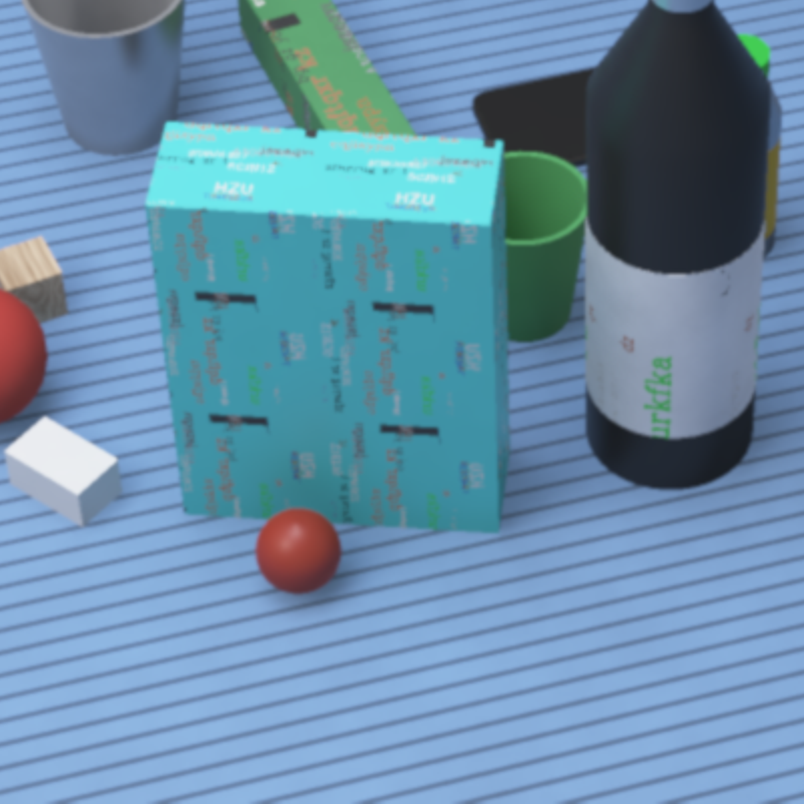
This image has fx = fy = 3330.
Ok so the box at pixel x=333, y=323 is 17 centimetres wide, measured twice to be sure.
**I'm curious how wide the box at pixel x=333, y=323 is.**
No need to estimate: it's 17 centimetres.

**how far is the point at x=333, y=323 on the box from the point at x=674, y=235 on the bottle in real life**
17 centimetres

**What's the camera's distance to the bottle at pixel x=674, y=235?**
It's 162 centimetres away.

